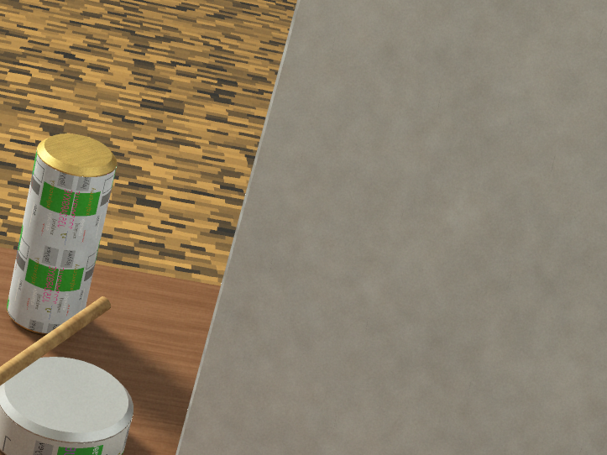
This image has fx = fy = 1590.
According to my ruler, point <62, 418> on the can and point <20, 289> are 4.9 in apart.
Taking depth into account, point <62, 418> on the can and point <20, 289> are 4.9 in apart.
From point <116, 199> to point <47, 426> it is 69.9 in.
